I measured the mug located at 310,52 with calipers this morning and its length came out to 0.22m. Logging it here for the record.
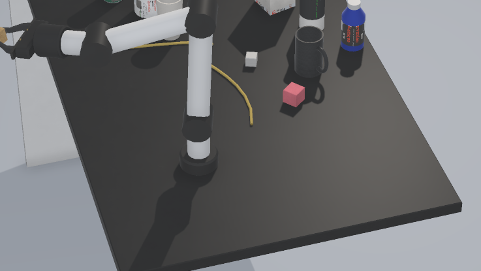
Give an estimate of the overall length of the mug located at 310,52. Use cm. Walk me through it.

Real size ~ 22.0 cm (from the question)
No estimate is needed, so the answer is 22.0 cm.
